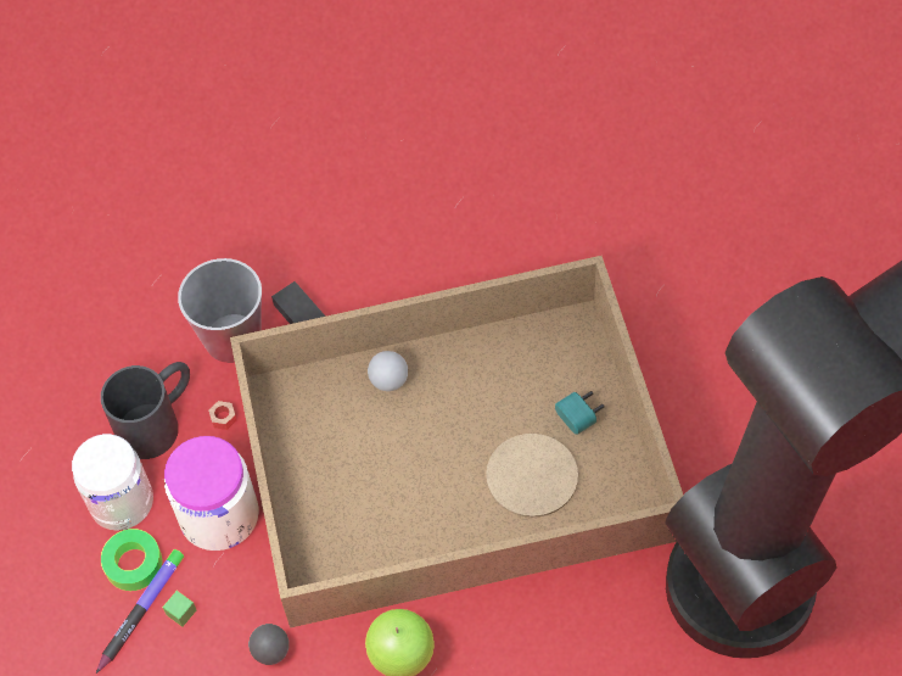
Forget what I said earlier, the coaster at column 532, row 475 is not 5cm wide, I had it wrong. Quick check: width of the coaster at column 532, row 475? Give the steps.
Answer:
Distance from the camera: about 180.5 cm
Endpoints: (487, 475), (577, 475)
Span in pixels = 577 - 487 = 90 px
Focal length: about 1770 px
Physical span = distance from the camera * span in pixels / focal length = 180.5 * 90 / 1770 = 9.2 cm
